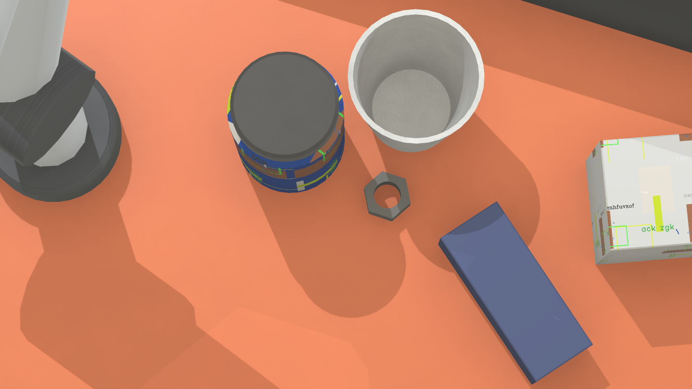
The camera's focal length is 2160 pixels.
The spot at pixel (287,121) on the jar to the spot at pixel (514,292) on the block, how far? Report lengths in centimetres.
~18.2 centimeters
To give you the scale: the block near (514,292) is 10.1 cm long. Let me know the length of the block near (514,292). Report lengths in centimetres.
10.1 centimeters
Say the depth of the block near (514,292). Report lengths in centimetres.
~126.6 centimeters
